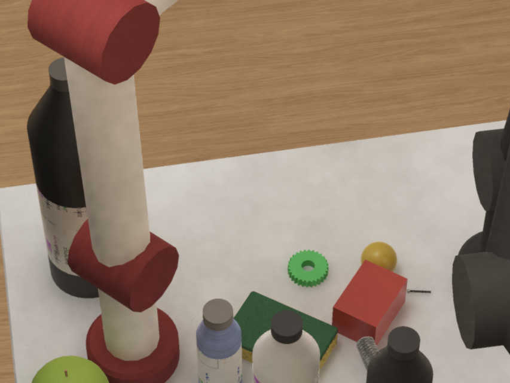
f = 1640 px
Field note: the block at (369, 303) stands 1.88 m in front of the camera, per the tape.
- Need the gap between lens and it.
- It's 1.88 m.
